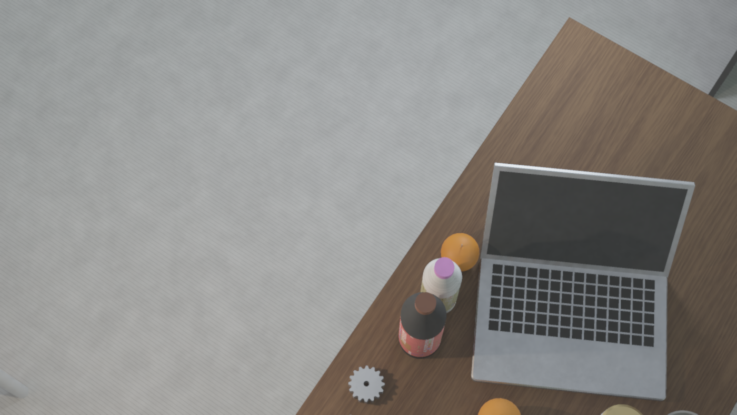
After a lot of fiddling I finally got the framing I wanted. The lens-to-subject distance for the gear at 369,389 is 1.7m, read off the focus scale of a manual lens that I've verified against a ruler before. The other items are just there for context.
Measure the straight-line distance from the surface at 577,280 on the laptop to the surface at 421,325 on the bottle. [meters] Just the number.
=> 0.32
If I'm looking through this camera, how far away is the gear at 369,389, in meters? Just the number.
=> 1.7
